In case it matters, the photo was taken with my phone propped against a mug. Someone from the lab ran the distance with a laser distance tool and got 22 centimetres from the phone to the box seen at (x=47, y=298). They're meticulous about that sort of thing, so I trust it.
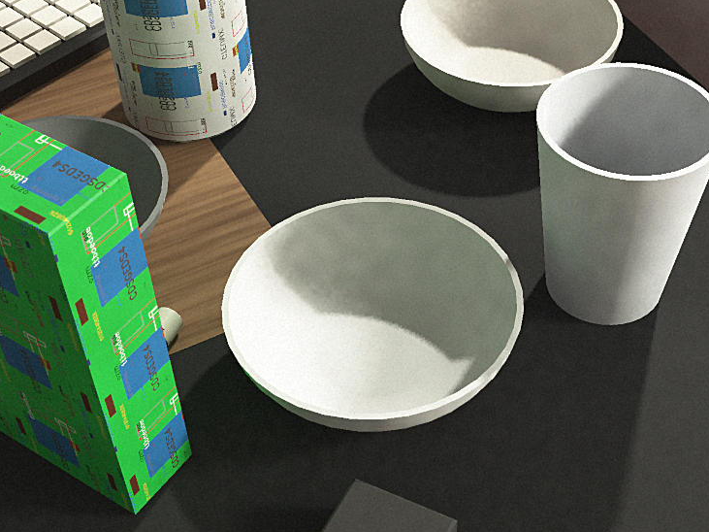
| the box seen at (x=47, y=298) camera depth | 22 centimetres |
